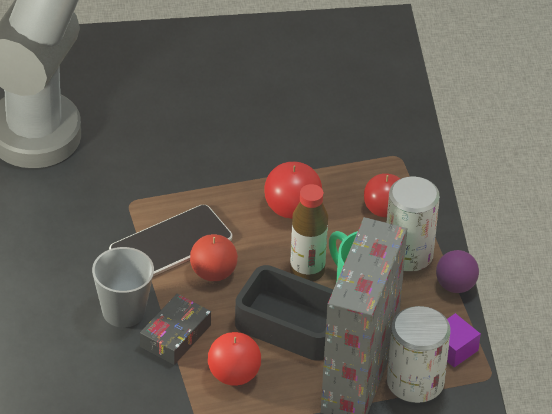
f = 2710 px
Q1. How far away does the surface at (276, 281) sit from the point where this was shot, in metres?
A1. 3.55 m

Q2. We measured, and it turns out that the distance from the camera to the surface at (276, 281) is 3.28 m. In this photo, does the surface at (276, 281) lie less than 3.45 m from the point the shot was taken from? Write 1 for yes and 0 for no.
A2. 1

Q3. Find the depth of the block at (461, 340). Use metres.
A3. 3.22 m

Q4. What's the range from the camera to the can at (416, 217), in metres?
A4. 3.26 m

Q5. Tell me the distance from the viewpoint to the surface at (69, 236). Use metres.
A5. 3.36 m

